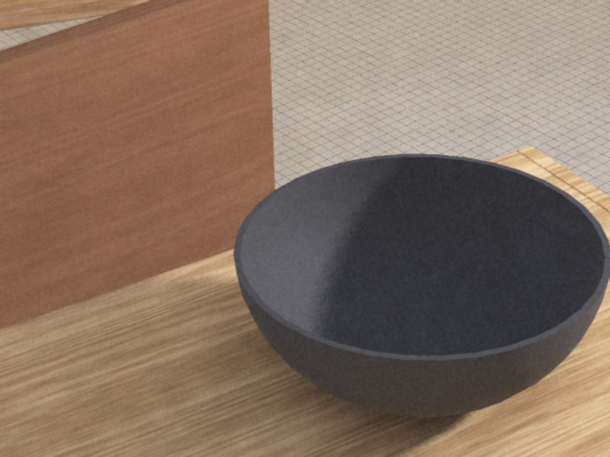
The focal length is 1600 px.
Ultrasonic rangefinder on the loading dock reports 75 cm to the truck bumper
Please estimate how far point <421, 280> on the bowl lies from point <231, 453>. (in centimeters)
14 centimeters
